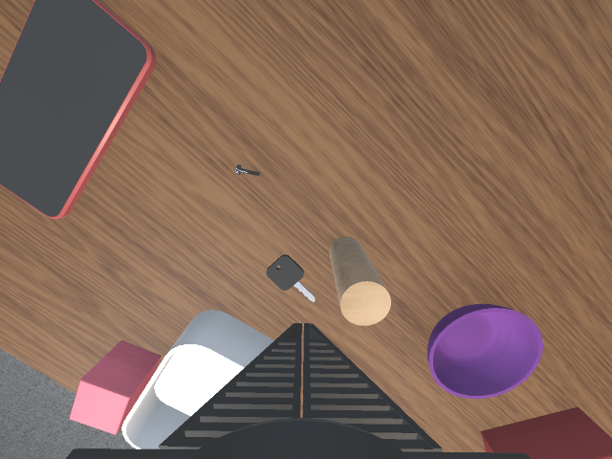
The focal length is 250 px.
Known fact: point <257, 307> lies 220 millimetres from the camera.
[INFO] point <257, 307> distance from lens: 220 millimetres
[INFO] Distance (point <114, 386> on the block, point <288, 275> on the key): 163 millimetres
